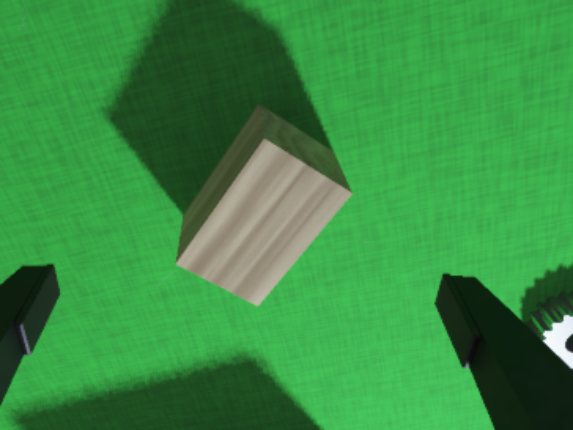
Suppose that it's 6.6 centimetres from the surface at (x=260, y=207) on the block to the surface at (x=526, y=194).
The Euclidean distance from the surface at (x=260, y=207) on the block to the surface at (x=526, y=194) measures 6.6 centimetres.
